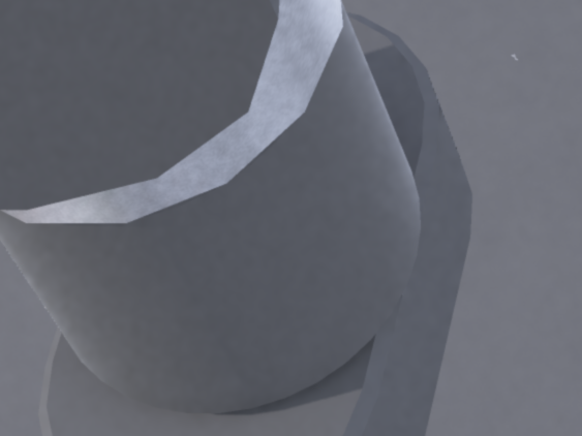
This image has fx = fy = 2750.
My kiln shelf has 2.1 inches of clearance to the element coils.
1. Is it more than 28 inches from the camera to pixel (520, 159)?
Yes.
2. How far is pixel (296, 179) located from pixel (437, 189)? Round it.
Approximately 3 inches.
